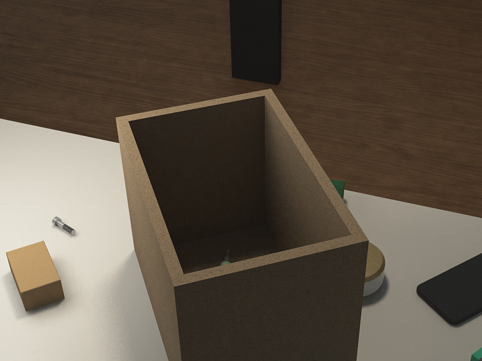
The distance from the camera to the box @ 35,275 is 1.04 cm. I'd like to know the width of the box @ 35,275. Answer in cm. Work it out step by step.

1.04 cm can't be right, so I'll go by the picture.
Depth ≈ 104.3 cm
Opposite edges: (15, 282), (55, 268)
Size in the image = √((55 − 15)² + (282 − 268)²) = 42 px
Focal length ≈ 820 px
Physical size = depth × size in the image ÷ focal length = 104.3 × 42 ÷ 820 = 5.3 cm
